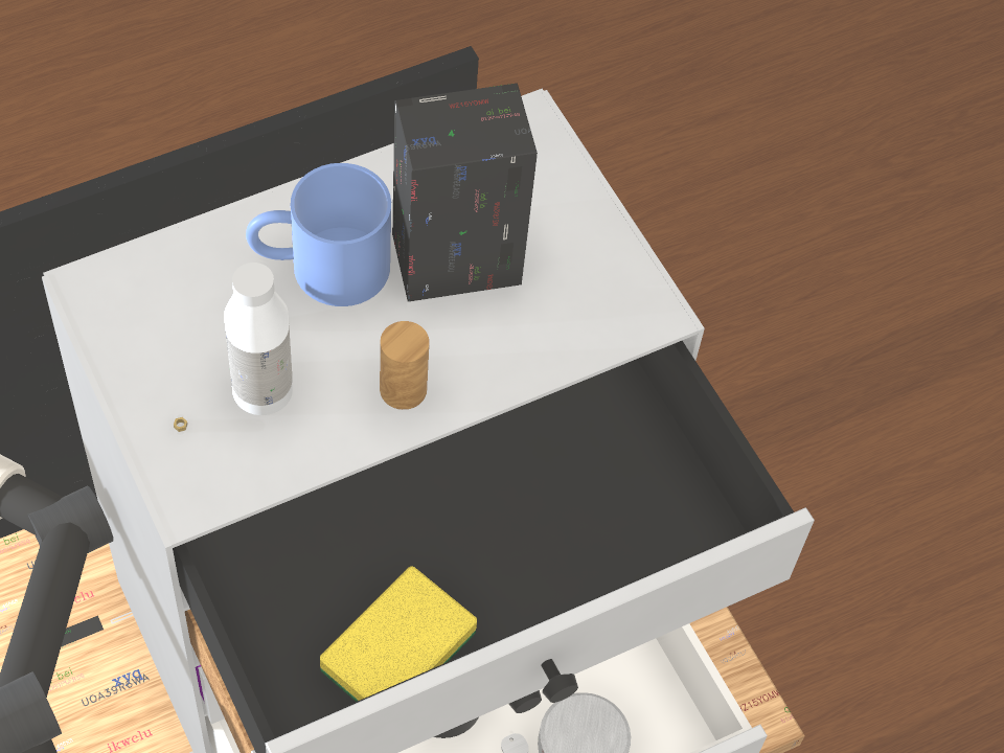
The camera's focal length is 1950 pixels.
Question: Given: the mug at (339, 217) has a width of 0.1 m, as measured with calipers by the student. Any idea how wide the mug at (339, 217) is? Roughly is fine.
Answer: From what you told me, 0.1 m.

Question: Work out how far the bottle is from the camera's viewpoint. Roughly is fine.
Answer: 1.4 m from the camera.

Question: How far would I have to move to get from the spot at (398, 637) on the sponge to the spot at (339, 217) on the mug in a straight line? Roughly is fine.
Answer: I get 0.3 m.

